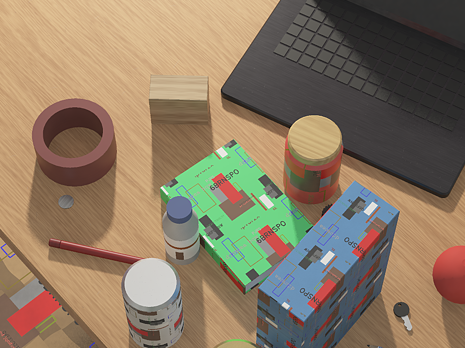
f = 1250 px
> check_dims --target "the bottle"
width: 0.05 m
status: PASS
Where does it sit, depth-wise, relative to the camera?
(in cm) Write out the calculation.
Physical size ≈ 5.0 cm (as stated)
Opposite edges: (163, 232), (198, 229)
Apparent size = √((198 − 163)² + (232 − 229)²) = 35 px
Depth = focal length × physical size / apparent size = 1250 × 5.0 / 35 = 178.6 cm
